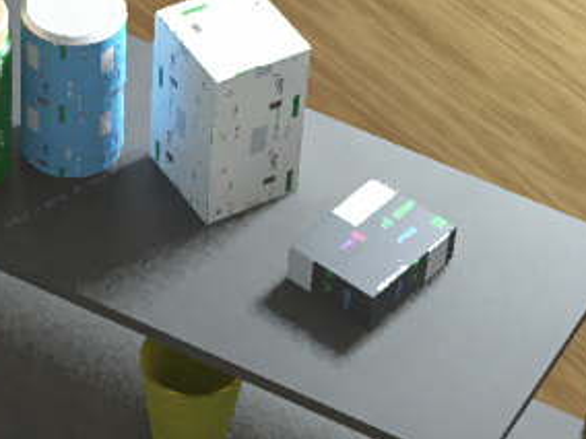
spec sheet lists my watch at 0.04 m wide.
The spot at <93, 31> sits 1.74 m from the camera.
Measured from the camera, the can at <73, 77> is 1.75 m away.
